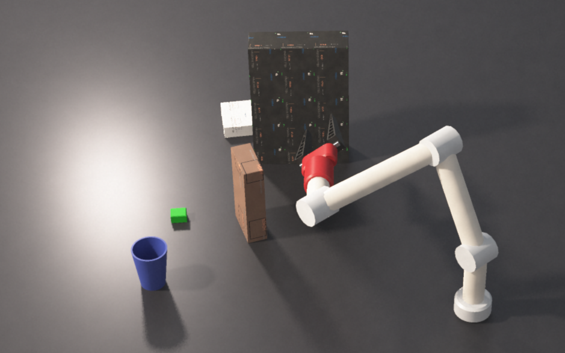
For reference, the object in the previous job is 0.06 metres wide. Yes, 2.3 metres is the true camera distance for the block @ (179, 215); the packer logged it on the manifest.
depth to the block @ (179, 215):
2.3 metres
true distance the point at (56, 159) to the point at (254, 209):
0.4 metres
